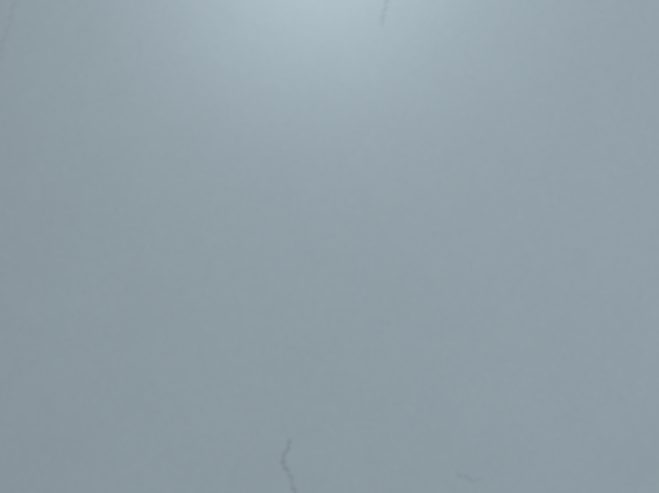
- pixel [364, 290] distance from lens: 8.6 inches
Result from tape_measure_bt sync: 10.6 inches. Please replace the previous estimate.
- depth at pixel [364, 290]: 10.6 inches
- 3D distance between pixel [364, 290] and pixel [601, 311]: 2.7 inches
